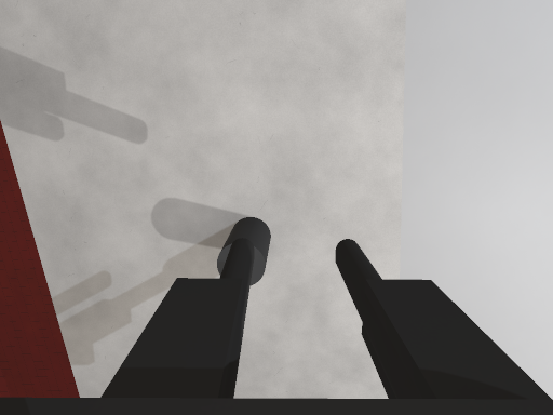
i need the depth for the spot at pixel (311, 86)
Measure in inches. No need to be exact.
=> The spot at pixel (311, 86) sits 10 inches from the camera.
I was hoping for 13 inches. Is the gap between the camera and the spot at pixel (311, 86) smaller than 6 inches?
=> no
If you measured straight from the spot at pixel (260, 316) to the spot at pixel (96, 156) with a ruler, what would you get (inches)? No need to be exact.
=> The distance from the spot at pixel (260, 316) to the spot at pixel (96, 156) is 8 inches.
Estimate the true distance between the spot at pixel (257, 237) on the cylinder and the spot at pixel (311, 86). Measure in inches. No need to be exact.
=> Measured point to point, the spot at pixel (257, 237) on the cylinder and the spot at pixel (311, 86) are 5 inches apart.
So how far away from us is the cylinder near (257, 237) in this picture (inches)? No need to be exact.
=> Measured from the camera, the cylinder near (257, 237) is 10 inches away.
